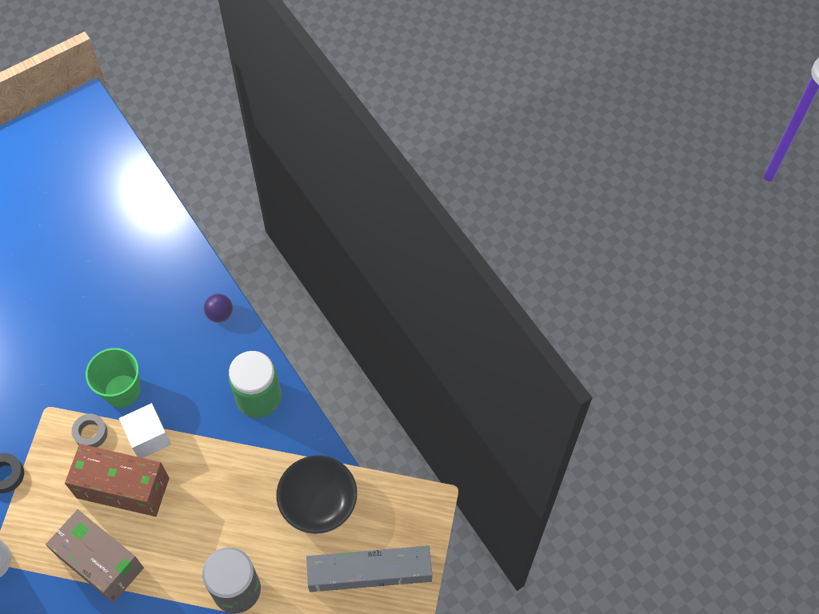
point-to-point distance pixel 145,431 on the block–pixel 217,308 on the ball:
0.24 m.
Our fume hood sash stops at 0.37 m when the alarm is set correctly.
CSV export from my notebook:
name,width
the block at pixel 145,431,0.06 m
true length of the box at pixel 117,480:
0.16 m.
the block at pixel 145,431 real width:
0.06 m.
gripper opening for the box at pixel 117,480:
0.09 m.
